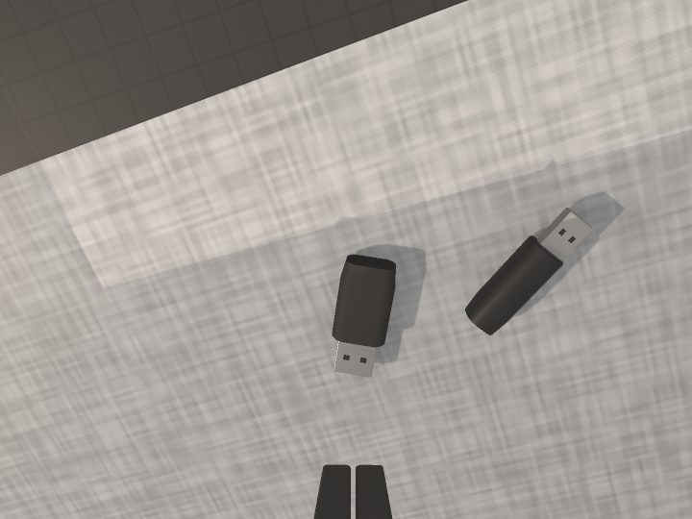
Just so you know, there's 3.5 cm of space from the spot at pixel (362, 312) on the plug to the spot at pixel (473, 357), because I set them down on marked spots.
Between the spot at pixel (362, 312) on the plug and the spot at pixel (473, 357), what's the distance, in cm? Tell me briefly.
Straight line: 3.5 cm.
